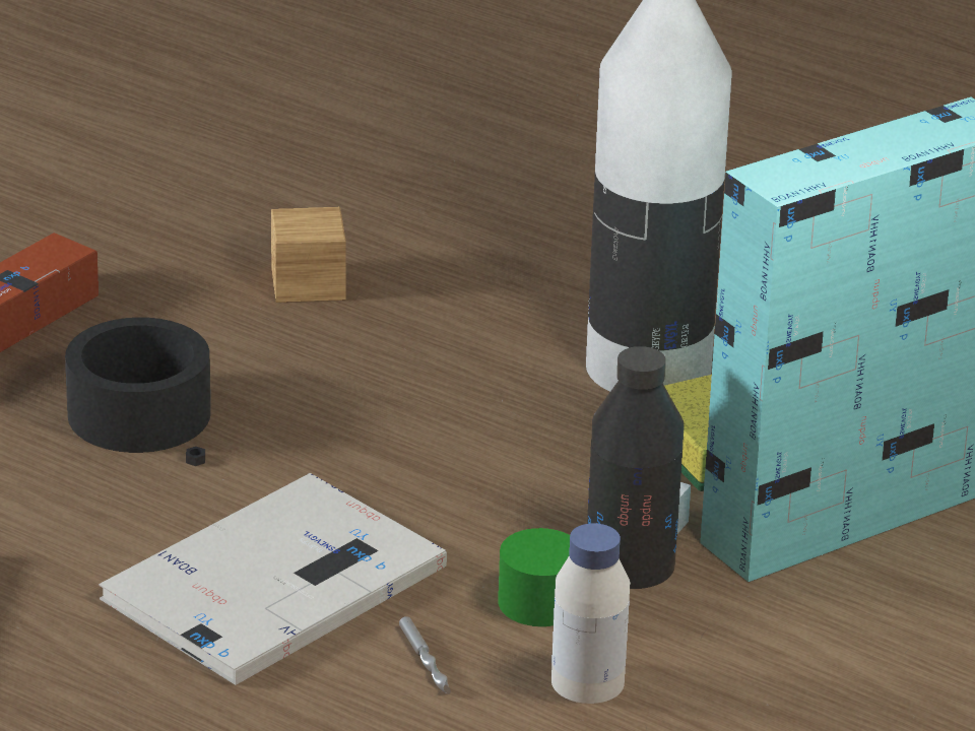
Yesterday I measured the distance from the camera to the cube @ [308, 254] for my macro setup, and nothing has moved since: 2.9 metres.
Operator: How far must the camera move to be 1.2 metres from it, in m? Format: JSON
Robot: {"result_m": 1.7}
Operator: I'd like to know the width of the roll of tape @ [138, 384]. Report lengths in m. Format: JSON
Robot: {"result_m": 0.11}
